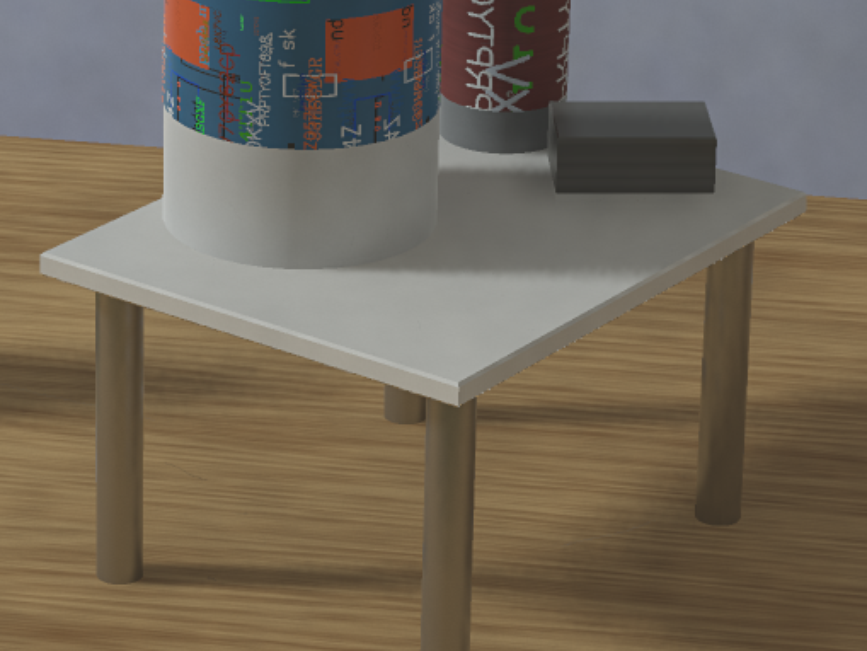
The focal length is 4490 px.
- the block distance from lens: 1.46 m.
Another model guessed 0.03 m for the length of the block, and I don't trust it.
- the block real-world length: 0.05 m.
